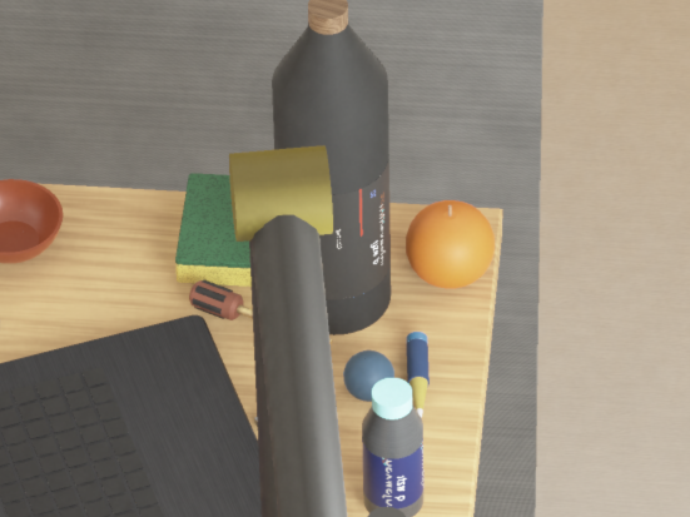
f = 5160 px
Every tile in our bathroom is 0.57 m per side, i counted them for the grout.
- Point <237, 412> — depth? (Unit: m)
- 3.97 m
